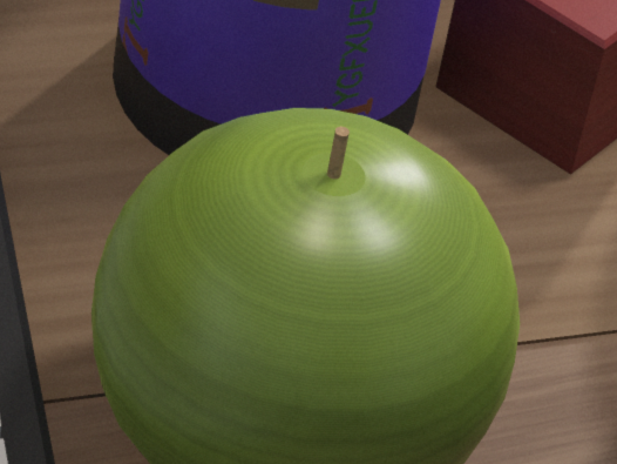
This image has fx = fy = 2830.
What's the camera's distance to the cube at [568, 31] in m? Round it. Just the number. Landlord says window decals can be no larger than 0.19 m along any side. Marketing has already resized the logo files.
0.59
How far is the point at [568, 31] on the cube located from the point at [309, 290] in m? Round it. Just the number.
0.13
